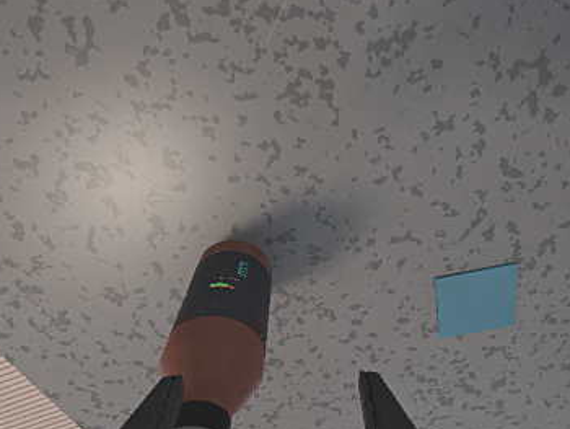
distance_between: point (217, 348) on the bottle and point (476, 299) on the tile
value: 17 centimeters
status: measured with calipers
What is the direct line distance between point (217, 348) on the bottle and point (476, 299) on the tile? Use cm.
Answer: 17cm
